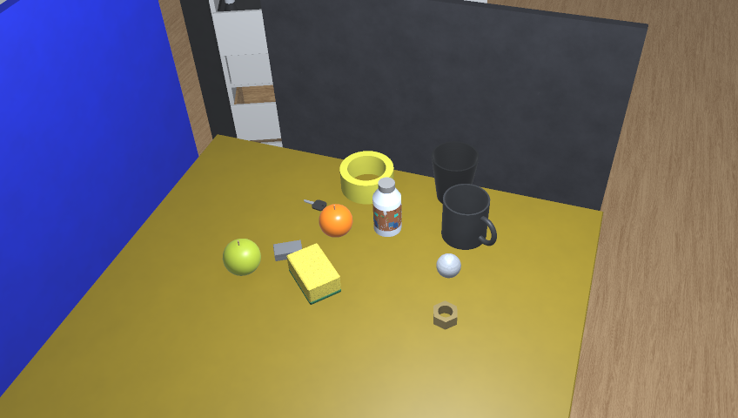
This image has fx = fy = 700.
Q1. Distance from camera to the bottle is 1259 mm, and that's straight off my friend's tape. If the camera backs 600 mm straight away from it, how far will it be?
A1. That would be 1859 mm.

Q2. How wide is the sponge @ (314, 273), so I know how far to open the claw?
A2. 66 mm wide.

